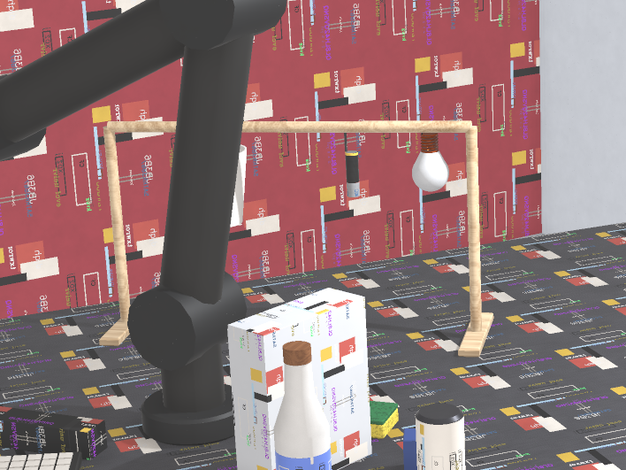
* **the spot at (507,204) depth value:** 19.9ft
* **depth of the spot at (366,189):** 18.9ft
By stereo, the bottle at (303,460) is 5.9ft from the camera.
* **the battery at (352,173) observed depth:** 7.9ft
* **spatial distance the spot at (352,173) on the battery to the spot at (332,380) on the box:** 1.6ft
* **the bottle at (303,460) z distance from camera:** 5.9ft
